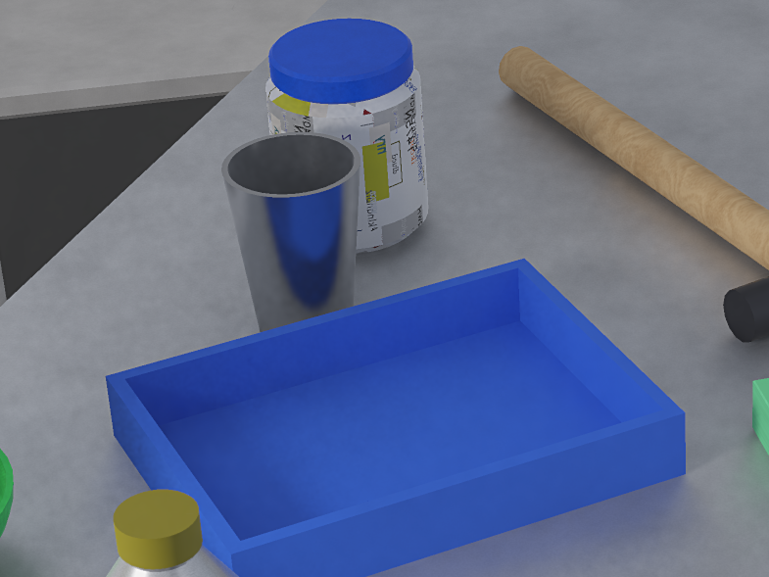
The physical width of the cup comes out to 6cm.
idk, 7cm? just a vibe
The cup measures 6cm across.
